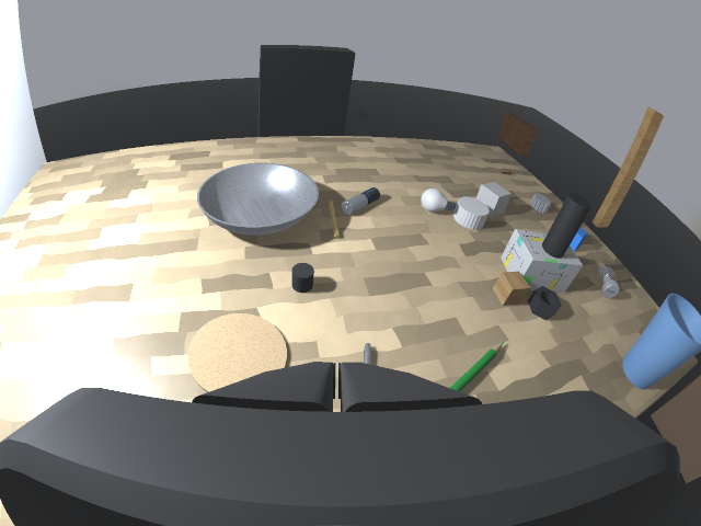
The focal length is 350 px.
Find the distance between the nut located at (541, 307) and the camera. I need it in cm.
40.1

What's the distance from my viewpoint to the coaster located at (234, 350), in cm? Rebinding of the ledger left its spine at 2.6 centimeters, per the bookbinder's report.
32

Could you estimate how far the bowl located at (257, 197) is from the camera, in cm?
51.4

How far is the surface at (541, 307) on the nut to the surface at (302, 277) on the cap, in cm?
30

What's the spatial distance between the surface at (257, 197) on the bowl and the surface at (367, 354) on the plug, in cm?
30.4

